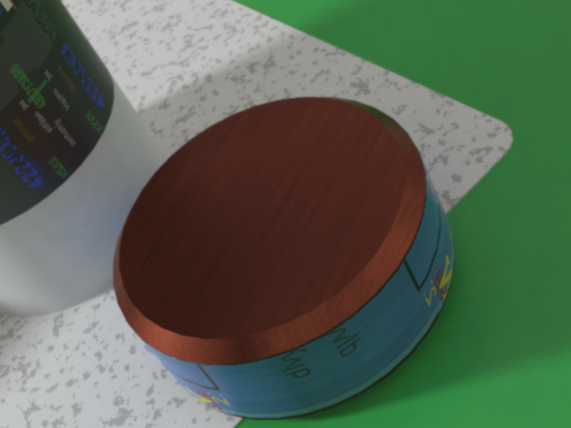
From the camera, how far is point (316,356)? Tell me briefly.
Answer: The scene depth at point (316,356) is 234 millimeters.
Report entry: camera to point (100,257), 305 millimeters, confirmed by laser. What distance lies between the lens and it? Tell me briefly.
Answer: The range from the camera to point (100,257) is 305 millimeters.
